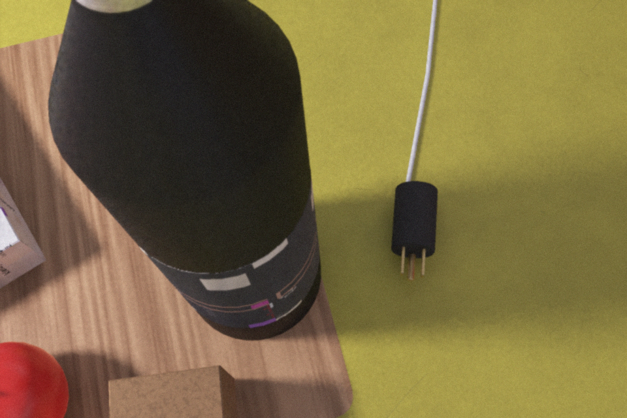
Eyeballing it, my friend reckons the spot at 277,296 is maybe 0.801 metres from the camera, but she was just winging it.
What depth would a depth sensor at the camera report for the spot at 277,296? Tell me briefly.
The spot at 277,296 is at a depth of 0.364 metres.
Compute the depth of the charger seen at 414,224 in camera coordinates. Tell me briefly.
The depth at the charger seen at 414,224 is 0.434 metres.
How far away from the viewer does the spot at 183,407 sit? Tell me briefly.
The spot at 183,407 sits 0.374 metres from the camera.
